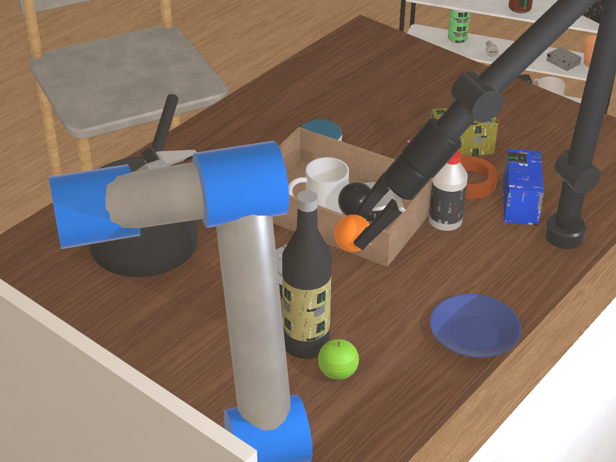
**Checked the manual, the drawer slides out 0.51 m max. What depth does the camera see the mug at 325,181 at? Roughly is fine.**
2.1 m

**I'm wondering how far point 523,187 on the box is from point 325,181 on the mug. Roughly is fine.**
0.4 m

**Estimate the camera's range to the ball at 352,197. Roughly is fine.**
2 m

